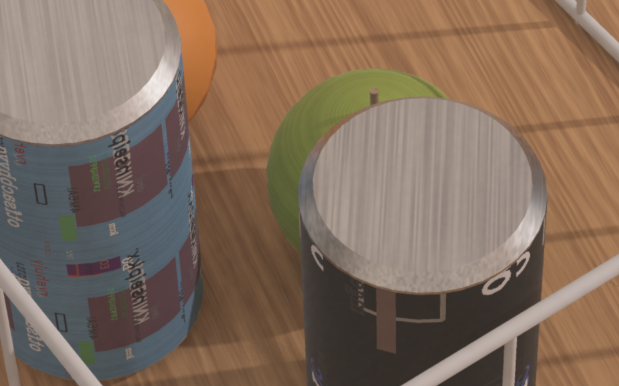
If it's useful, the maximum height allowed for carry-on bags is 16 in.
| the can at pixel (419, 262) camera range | 29.6 in |
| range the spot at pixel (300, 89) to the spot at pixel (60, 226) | 6.1 in |
